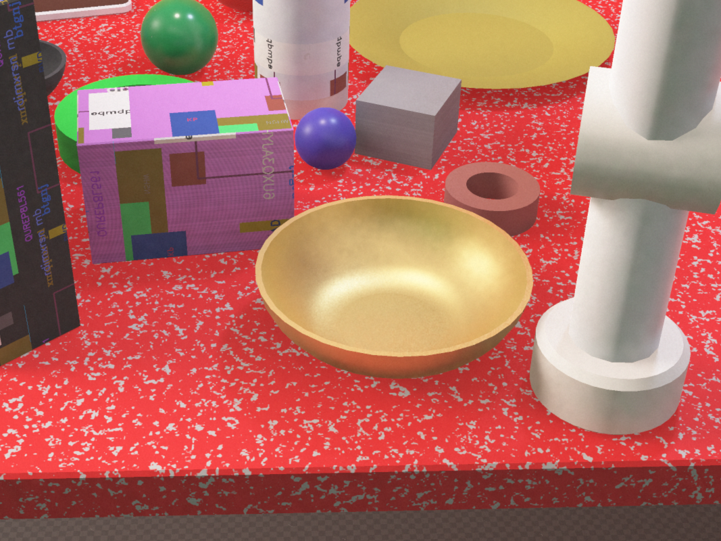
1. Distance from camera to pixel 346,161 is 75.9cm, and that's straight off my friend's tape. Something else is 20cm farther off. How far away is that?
95.9cm.
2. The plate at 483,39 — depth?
91.4cm.
